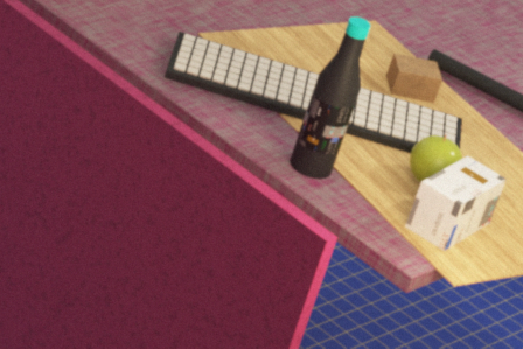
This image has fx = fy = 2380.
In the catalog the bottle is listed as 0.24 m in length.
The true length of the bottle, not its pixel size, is 0.24 m.
